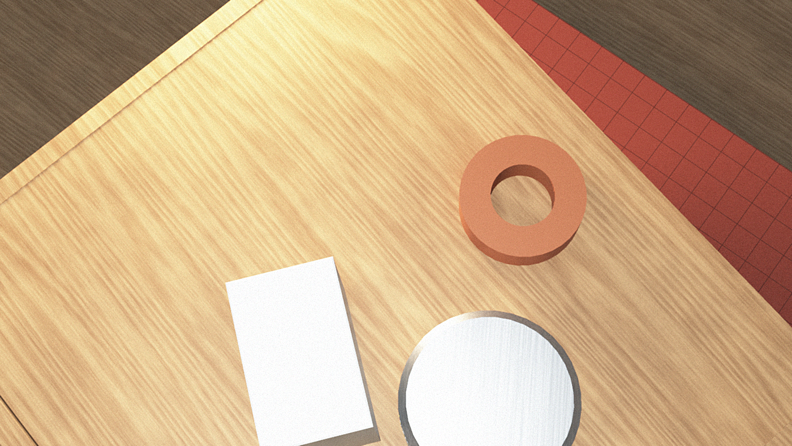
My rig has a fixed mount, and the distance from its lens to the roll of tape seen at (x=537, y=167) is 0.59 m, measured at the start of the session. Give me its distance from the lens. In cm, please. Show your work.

Depth ≈ 59.0 cm (as stated)
There's nothing to calculate: the depth is 59.0 cm.
